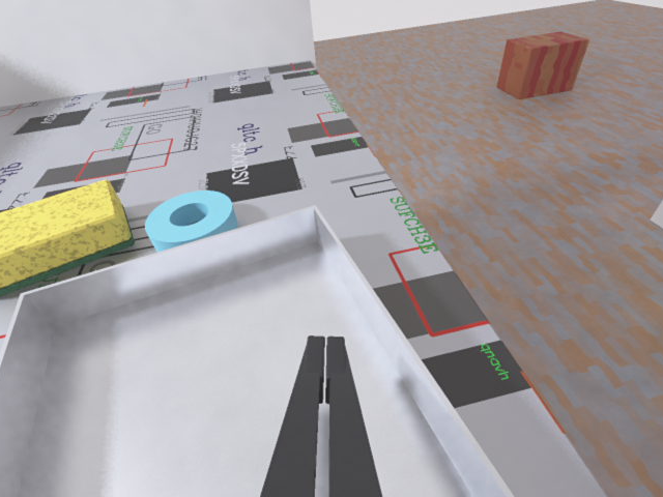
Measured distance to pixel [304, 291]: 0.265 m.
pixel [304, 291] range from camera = 0.265 m
